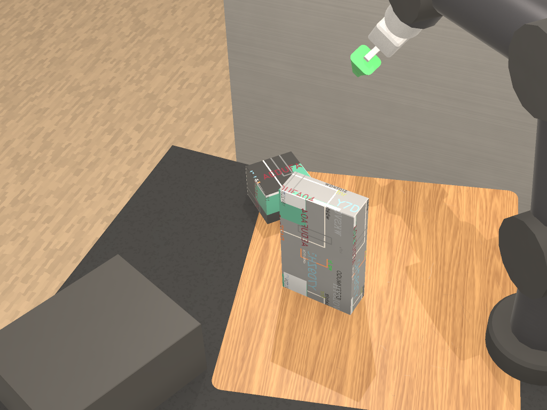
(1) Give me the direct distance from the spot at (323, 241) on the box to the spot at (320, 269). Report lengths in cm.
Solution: Straight line: 5 centimetres.
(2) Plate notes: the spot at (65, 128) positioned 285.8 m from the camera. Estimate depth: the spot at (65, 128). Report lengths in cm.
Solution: About 285.8 centimetres, going by the photo. Is 285.8 m a typo?
